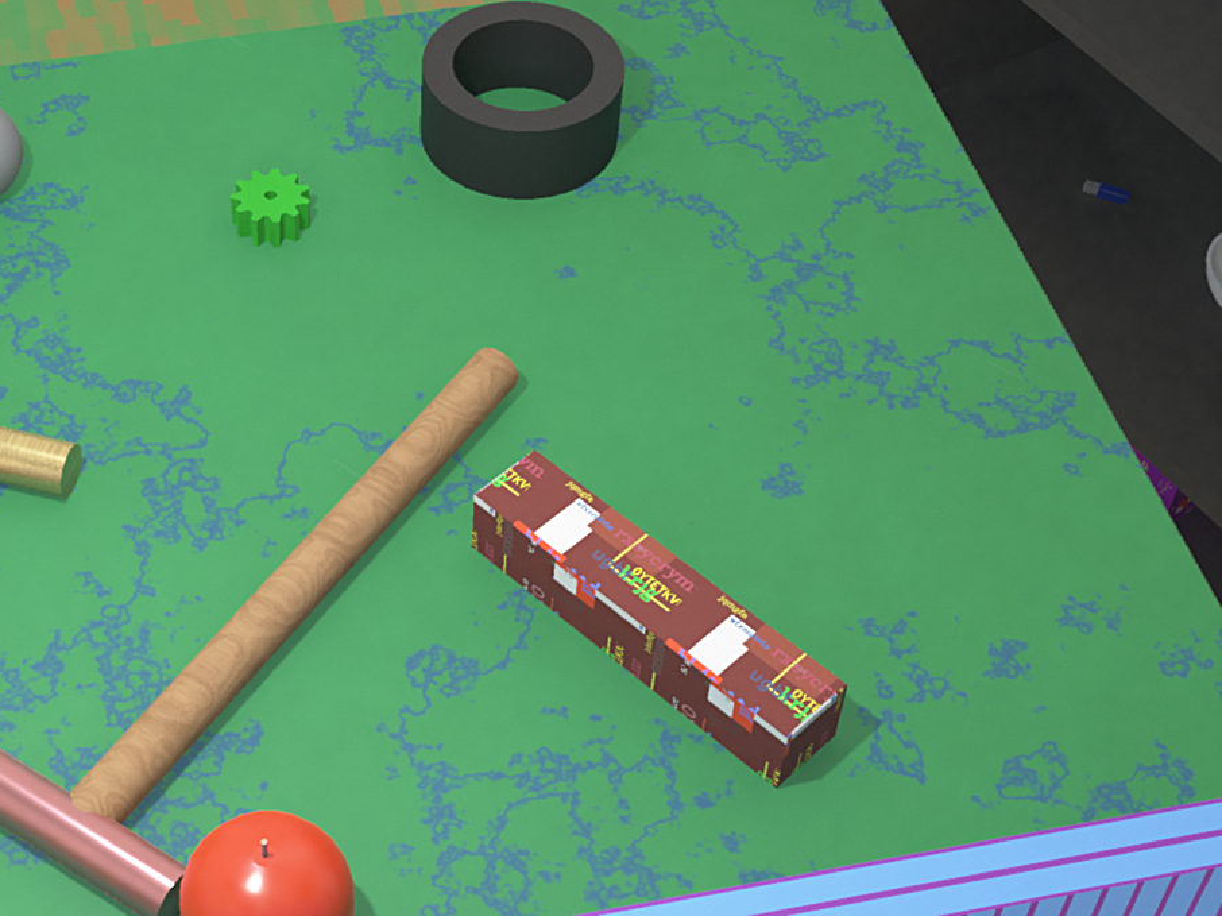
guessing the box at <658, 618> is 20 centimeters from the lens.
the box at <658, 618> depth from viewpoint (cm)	103.2
